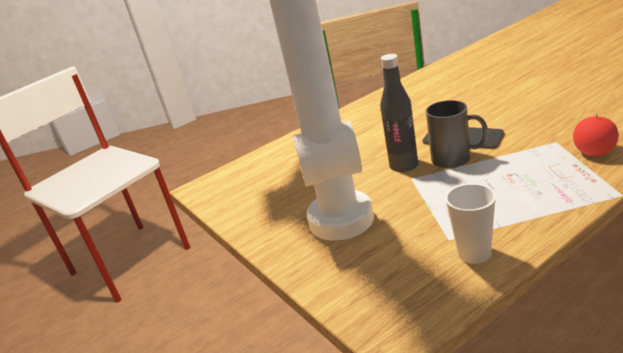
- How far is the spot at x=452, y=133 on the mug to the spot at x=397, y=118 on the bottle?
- 4.2 inches
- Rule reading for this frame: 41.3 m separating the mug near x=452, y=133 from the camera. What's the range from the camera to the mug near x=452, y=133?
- Roughly 41.3 inches. The 41.3 m figure must have the wrong number or unit.
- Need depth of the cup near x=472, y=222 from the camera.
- 31.1 inches
